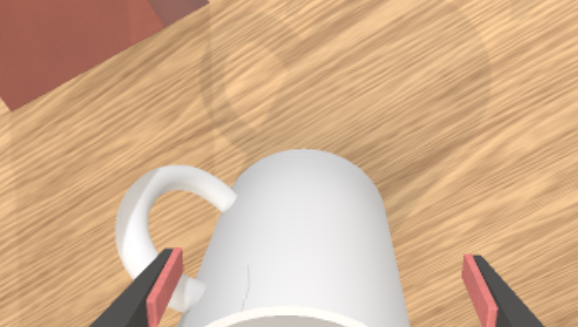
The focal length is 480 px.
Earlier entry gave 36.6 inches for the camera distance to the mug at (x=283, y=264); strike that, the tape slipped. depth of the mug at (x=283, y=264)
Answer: ~6 inches
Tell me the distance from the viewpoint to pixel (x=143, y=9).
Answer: ~5.7 inches
